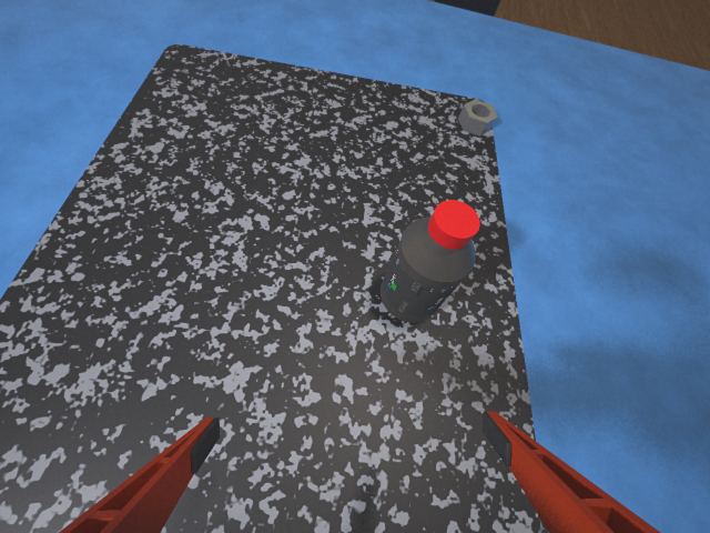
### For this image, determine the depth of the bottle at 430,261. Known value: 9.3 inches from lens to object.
9.3 inches.

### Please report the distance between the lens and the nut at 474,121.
17 inches.

